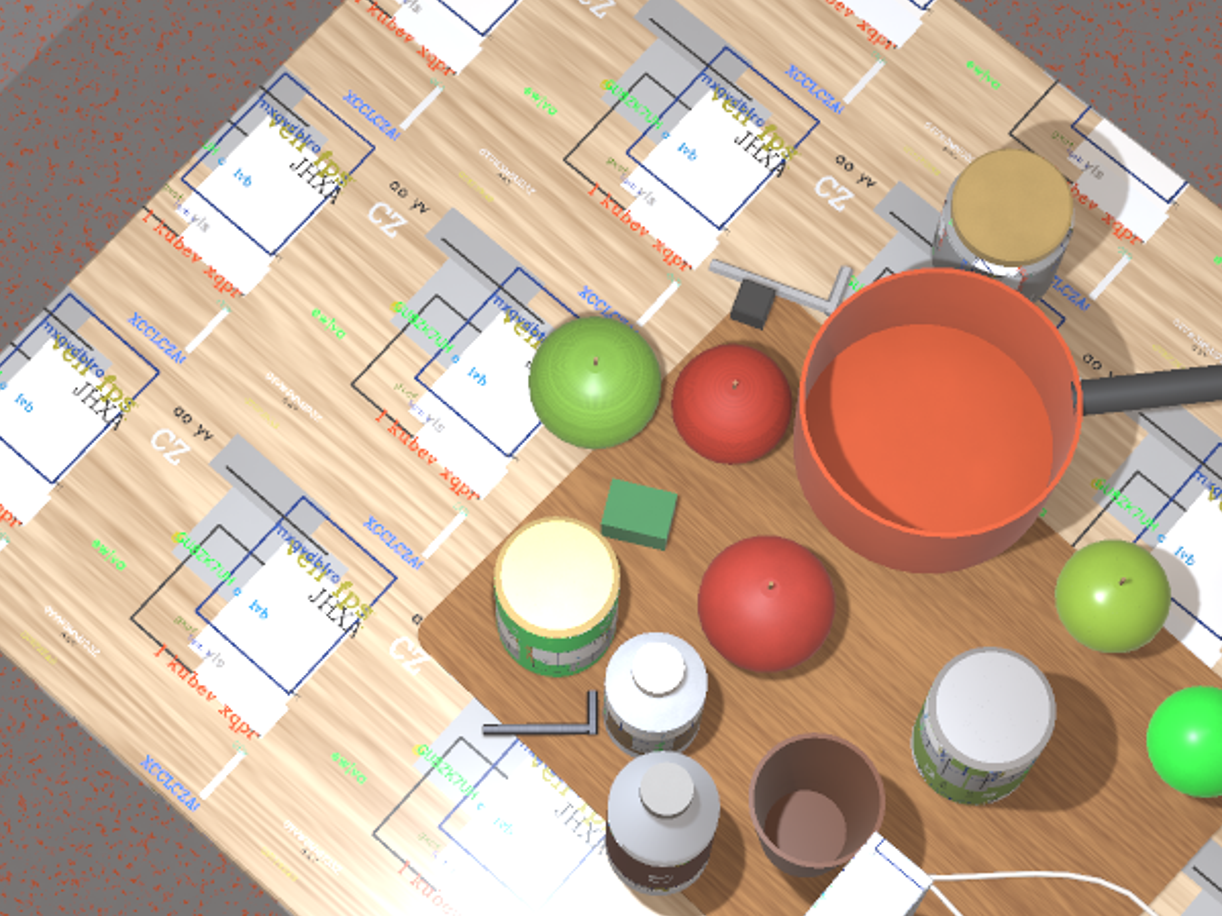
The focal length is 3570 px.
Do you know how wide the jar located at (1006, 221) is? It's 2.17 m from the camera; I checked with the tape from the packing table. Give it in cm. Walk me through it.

Depth = 217.0 cm (your figure)
Endpoints: (946, 196), (1067, 240)
Size in the image = sqrt((1067 - 946)**2 + (240 - 196)**2) = 129 px
Physical size = depth * size in the image / focal length = 217.0 * 129 / 3570 = 7.8 cm
